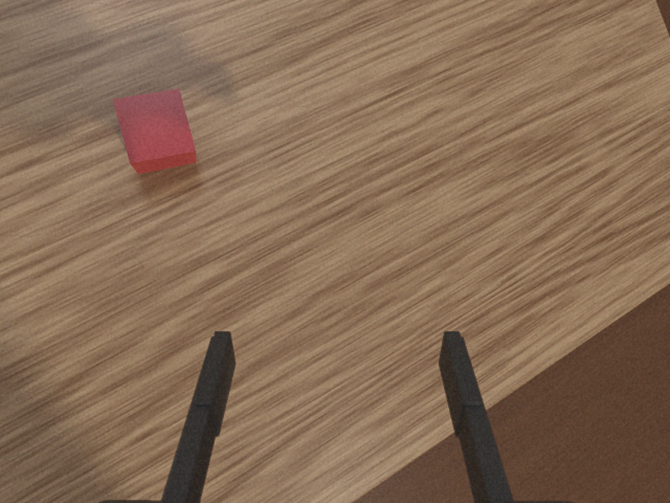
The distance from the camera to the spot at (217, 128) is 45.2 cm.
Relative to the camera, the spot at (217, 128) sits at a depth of 45.2 cm.
